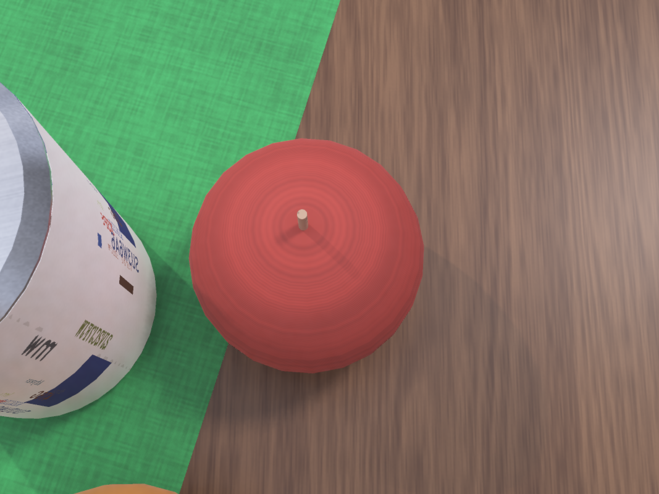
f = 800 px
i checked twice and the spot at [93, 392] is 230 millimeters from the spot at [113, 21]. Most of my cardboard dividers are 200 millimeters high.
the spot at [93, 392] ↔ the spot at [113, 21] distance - 230 millimeters.
